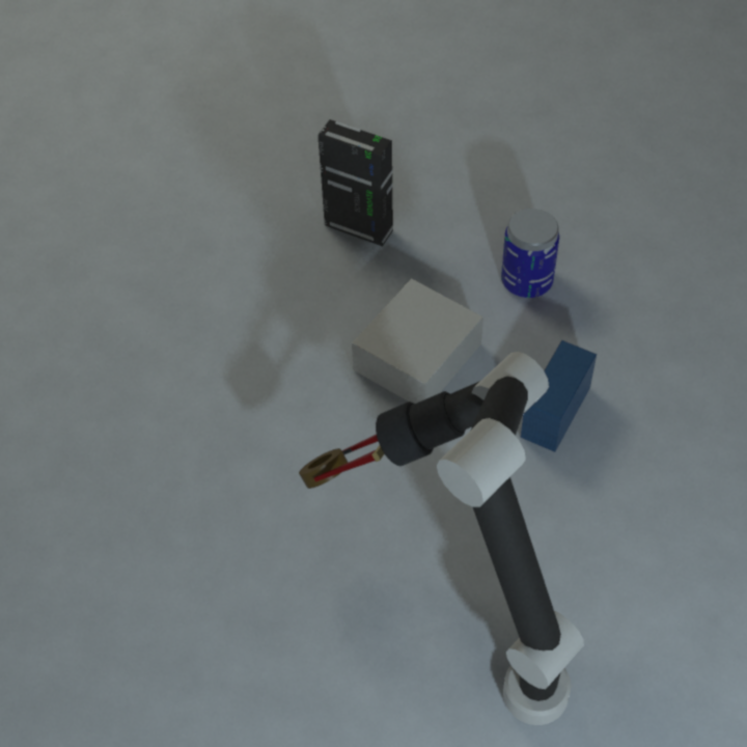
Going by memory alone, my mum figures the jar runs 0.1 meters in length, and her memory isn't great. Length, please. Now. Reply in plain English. around 0.13 meters
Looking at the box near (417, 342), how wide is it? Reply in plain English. About 0.13 meters.
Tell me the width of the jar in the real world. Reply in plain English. Approximately 0.07 meters.
